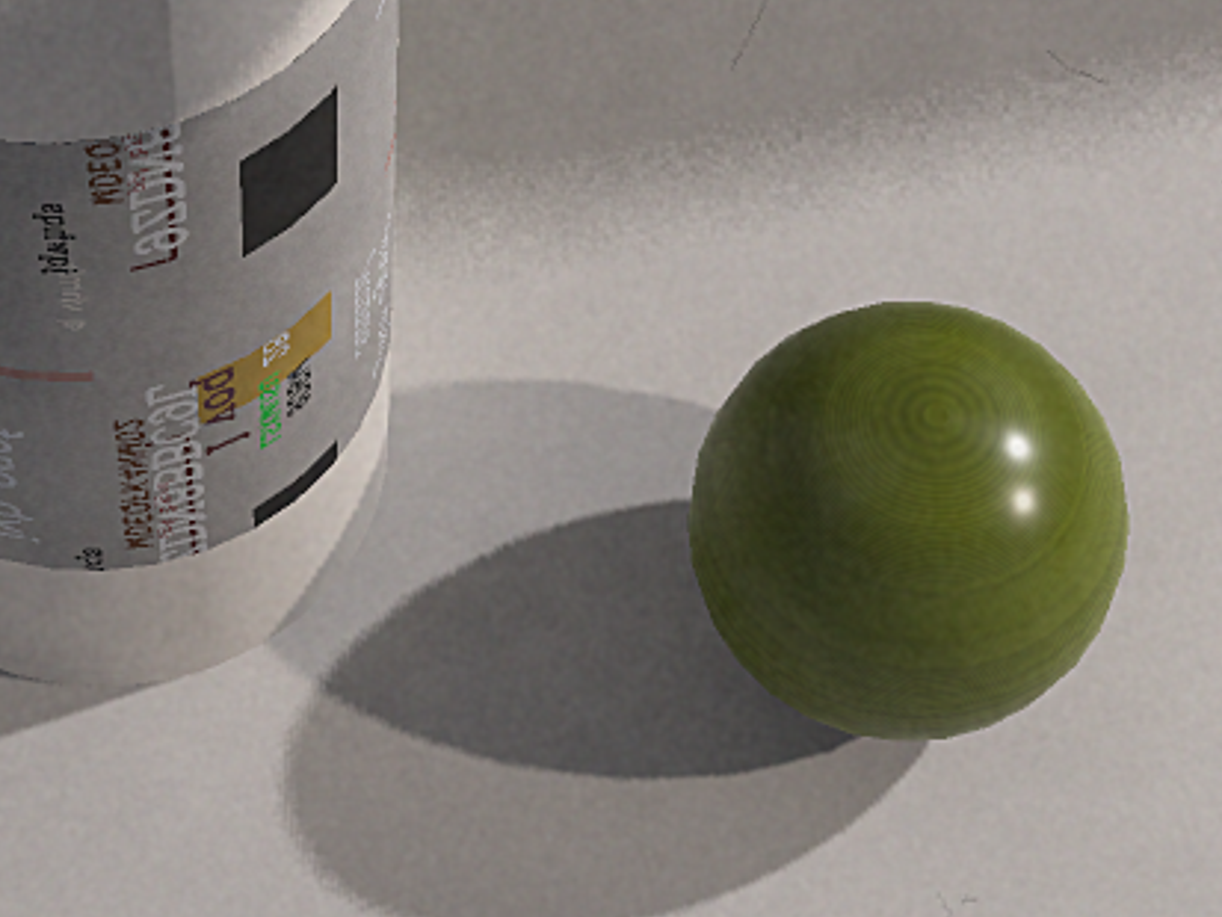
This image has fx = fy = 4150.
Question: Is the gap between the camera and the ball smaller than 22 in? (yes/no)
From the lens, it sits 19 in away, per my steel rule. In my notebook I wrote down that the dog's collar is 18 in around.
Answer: yes

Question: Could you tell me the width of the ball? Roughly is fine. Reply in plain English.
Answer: 2 in

